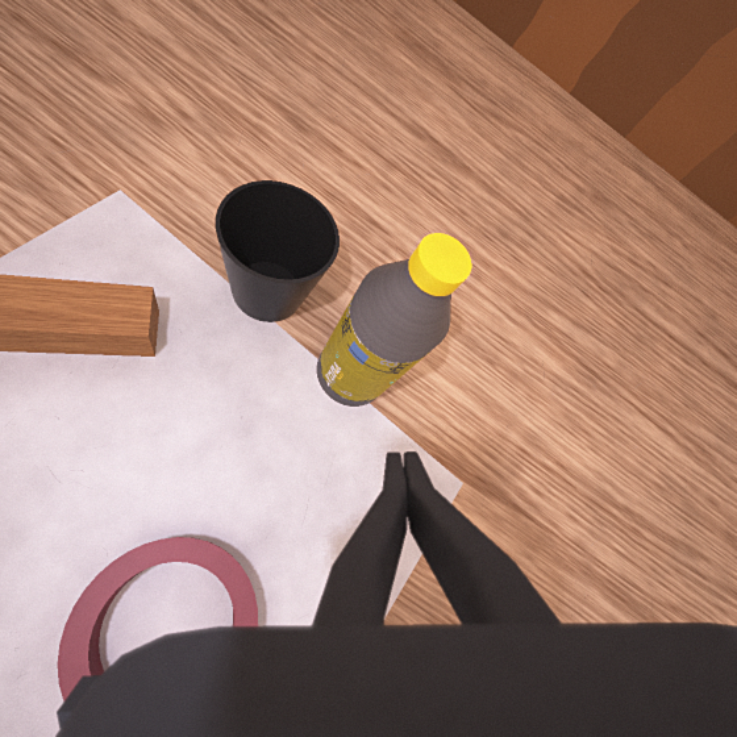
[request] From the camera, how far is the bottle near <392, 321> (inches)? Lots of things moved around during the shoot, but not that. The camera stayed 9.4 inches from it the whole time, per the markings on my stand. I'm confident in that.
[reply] 9.4 inches
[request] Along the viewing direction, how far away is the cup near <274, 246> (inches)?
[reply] approximately 14.1 inches
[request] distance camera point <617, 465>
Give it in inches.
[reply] approximately 16.7 inches
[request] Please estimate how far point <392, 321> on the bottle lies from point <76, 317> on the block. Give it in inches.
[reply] approximately 8.1 inches
